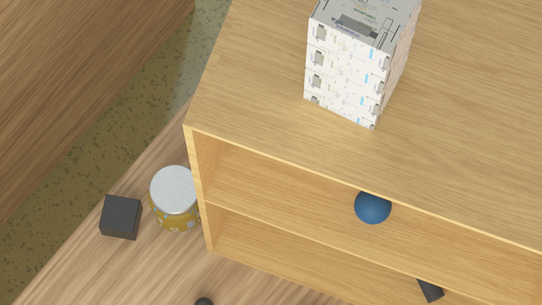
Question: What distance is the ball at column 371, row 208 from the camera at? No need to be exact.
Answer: roughly 1.6 meters

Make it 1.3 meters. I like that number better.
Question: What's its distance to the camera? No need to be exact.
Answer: roughly 1.6 meters

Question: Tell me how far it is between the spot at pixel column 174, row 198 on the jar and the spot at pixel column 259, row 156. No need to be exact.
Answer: roughly 0.2 meters

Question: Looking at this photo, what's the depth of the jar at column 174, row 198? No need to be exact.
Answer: roughly 1.8 meters

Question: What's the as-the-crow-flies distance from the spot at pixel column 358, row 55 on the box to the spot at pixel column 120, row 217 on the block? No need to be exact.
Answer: roughly 0.7 meters

